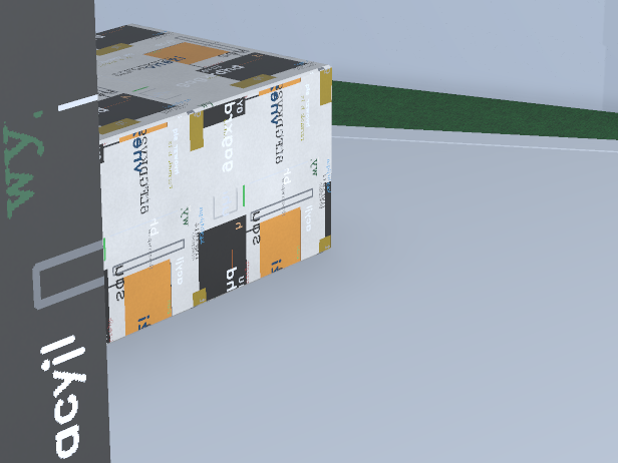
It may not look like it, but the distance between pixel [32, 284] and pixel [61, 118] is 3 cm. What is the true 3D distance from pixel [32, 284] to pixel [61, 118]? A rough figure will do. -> 3 cm
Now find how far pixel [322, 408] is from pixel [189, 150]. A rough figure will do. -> 9 cm
